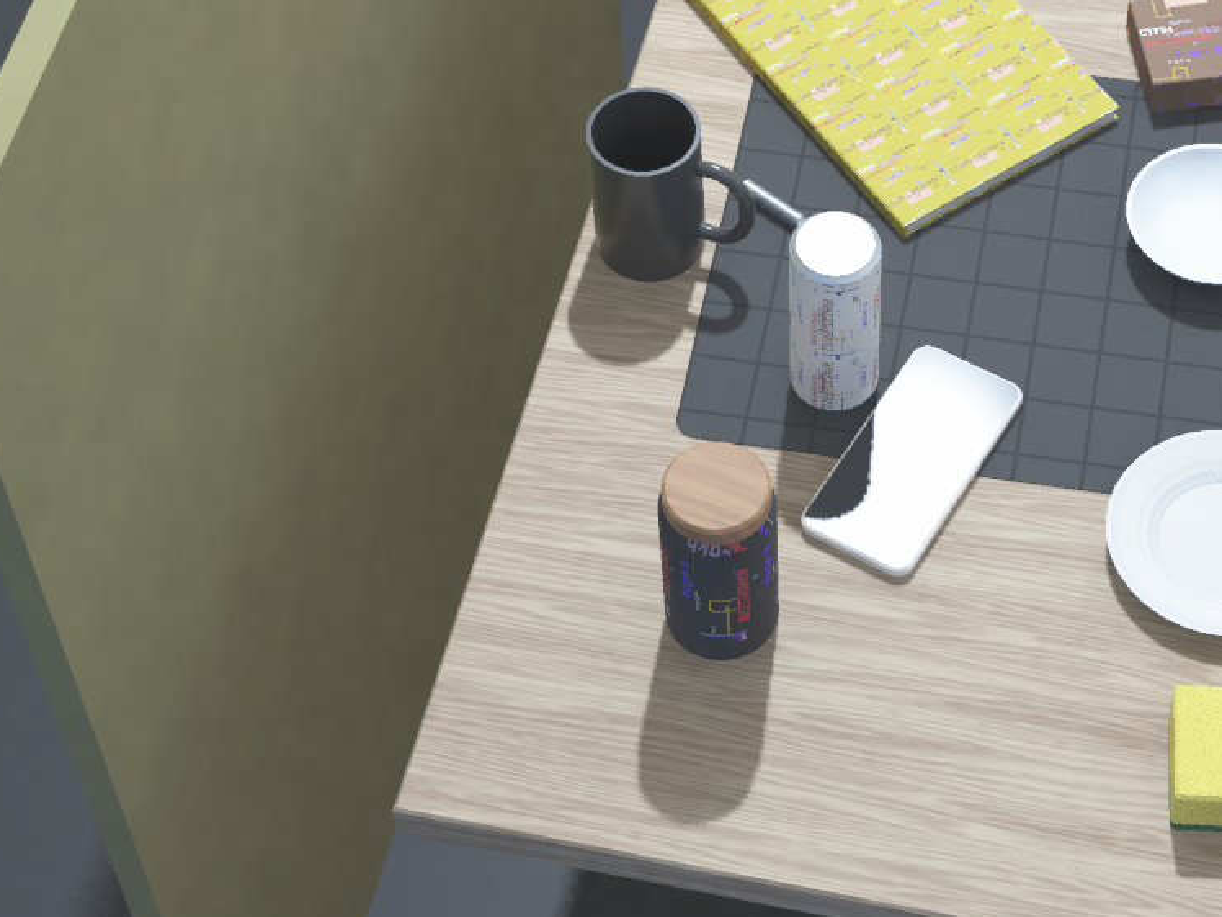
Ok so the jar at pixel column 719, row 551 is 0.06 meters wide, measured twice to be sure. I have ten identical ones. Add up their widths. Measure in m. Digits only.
0.6

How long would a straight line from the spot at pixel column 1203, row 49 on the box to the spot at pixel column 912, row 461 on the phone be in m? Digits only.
0.34

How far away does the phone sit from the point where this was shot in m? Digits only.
1.86

